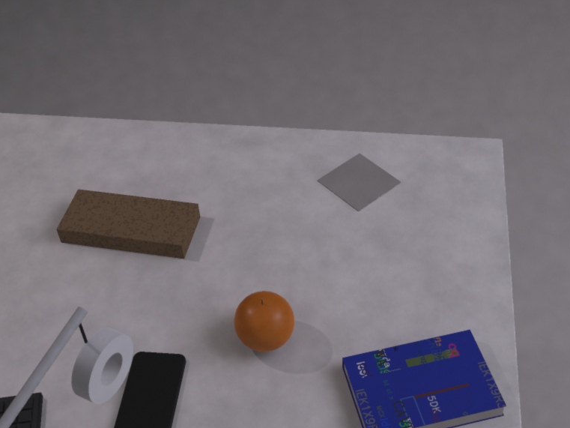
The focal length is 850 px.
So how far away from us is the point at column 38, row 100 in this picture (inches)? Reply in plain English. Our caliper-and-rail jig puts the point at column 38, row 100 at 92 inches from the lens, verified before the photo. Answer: The depth is 92 inches.
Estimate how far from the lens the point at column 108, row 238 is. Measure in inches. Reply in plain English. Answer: That's 38.9 inches.
